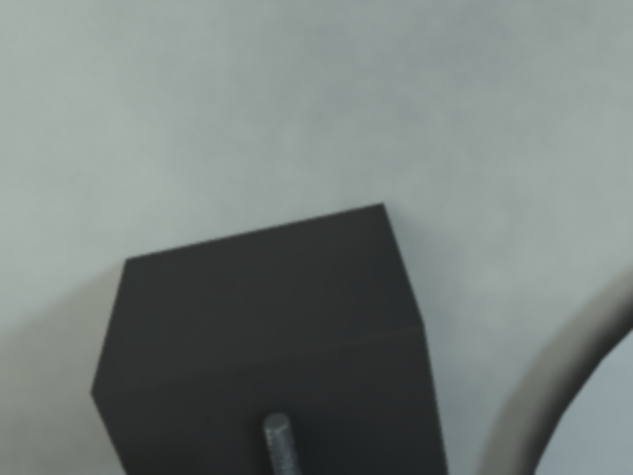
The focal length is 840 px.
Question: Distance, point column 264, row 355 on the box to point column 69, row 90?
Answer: 2.9 in

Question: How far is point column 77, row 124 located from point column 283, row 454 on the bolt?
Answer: 3.4 in

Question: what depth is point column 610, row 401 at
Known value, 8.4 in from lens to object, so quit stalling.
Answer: 8.4 in

